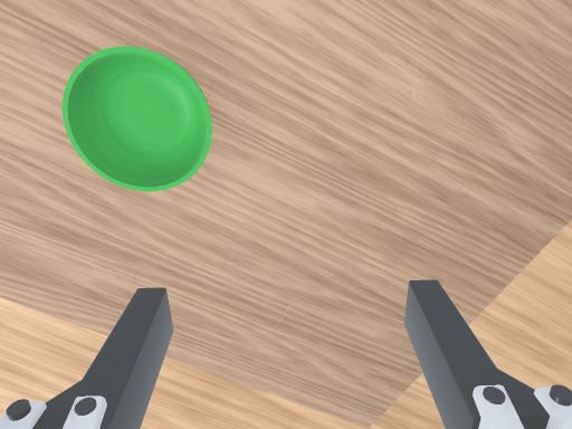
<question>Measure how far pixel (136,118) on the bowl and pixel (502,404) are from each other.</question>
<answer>239 mm</answer>
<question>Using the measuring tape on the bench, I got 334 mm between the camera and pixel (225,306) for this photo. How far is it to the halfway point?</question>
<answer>167 mm</answer>
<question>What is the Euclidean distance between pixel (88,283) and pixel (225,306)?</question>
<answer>105 mm</answer>
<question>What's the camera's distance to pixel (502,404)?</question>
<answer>91 mm</answer>
